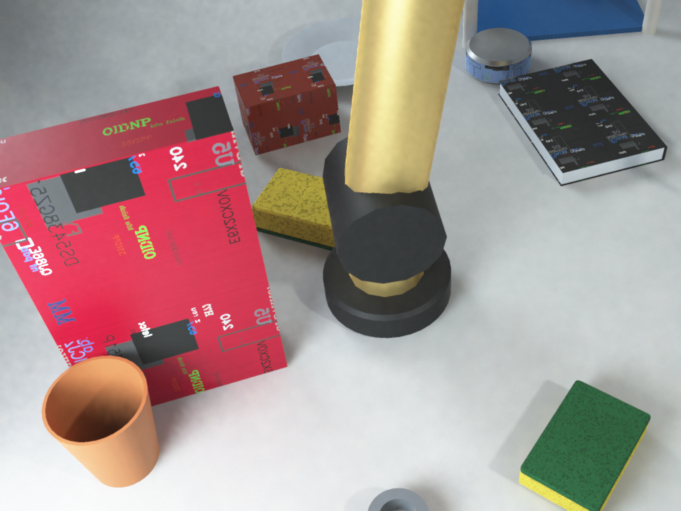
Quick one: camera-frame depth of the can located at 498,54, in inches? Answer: about 42.8 inches
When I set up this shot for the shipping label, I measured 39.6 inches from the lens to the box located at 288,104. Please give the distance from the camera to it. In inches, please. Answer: 39.6 inches
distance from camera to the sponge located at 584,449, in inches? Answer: about 27.8 inches
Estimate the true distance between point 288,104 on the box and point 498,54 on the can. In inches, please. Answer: about 11.3 inches
